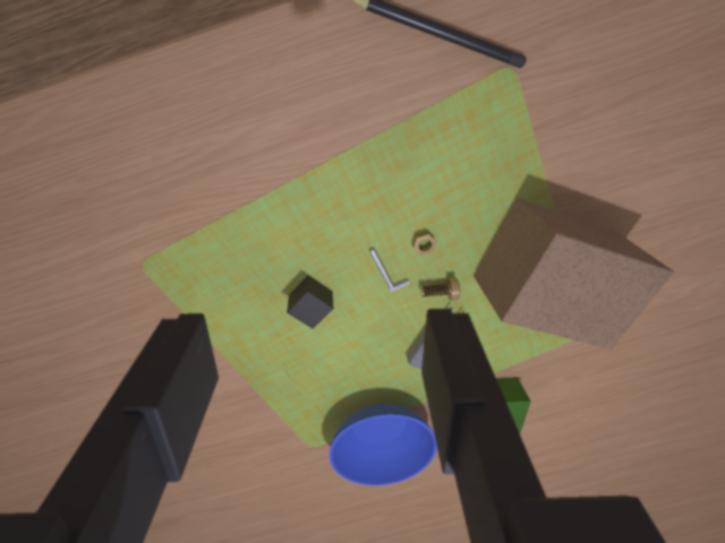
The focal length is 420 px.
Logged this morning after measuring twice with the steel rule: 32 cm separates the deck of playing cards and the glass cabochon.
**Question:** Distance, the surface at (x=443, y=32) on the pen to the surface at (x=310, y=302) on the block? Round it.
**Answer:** Around 20 cm.

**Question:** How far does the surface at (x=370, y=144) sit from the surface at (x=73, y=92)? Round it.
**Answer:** I'd say 19 cm.

